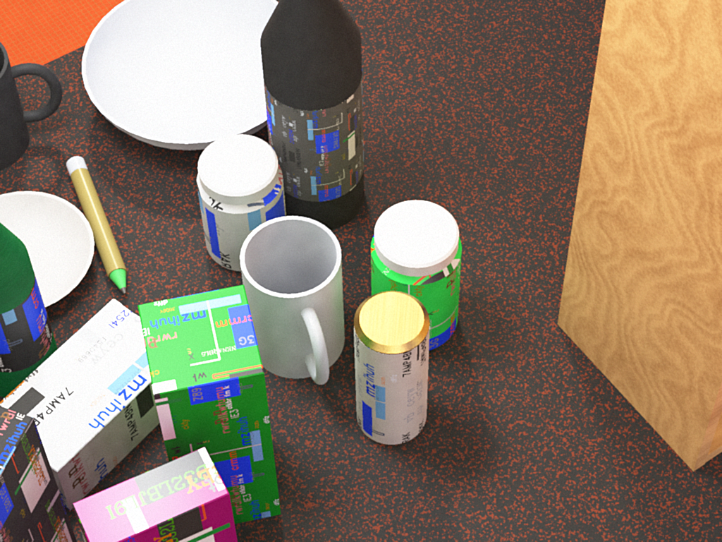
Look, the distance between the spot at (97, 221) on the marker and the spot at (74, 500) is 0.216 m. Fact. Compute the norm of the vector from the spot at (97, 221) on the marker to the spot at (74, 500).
0.216 m
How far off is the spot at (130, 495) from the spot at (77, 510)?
roughly 0.029 m
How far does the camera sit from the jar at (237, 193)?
roughly 1.054 m
